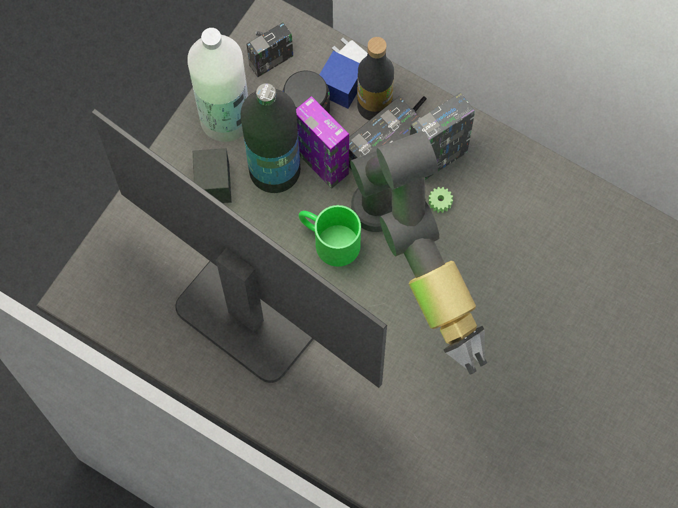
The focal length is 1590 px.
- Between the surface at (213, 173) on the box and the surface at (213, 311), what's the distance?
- Approx. 0.23 meters.
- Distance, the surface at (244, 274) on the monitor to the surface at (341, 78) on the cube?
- Approx. 0.5 meters.
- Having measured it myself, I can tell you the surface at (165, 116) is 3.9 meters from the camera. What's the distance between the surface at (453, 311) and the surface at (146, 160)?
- Approx. 0.52 meters.
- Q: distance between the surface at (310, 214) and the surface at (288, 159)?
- Approx. 0.1 meters.
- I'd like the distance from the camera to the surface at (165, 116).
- 3.9 meters.
